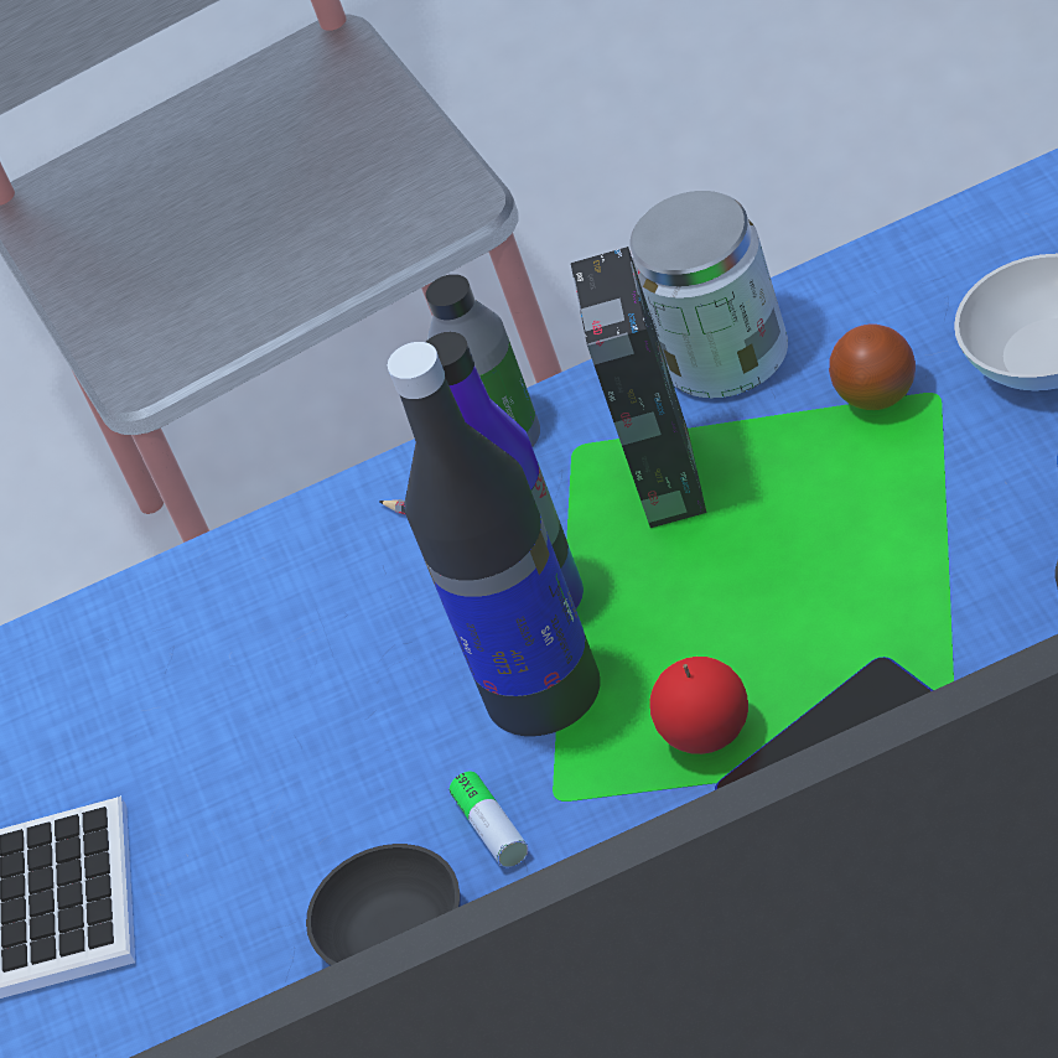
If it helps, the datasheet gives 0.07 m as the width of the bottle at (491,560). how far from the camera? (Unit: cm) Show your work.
True span = 7.0 cm, as given
Edges: (424, 559), (540, 515)
Span in the image = sqrt((540 - 424)**2 + (559 - 515)**2) = 124 px
Focal length ~ 3560 px
Distance = focal length * true span / span in the image = 3560 * 7.0 / 124 = 201.0 cm
